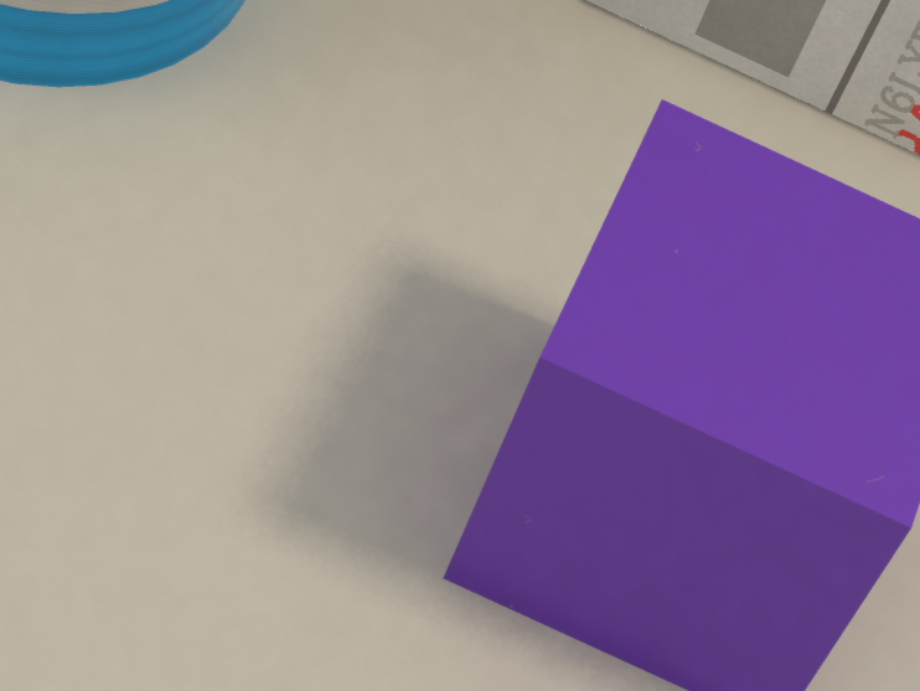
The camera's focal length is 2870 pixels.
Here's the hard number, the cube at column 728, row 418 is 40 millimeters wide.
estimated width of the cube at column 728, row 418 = 40 millimeters.
